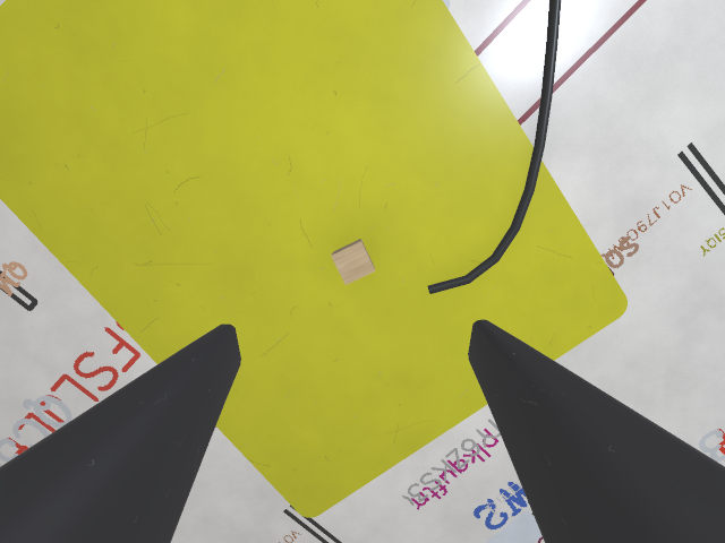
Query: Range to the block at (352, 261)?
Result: 204 mm
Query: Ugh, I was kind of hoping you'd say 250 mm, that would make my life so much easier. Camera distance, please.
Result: 204 mm
